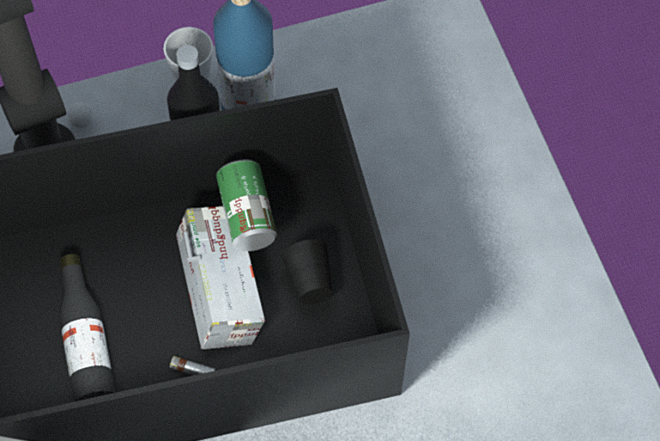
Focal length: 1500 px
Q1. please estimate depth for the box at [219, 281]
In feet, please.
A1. approximately 7.1 feet

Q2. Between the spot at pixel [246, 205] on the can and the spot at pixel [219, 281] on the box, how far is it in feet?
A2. approximately 0.4 feet

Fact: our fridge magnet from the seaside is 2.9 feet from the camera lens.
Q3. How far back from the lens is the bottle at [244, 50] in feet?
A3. approximately 7.2 feet

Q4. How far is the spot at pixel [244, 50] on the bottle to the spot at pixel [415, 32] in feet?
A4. approximately 1.3 feet

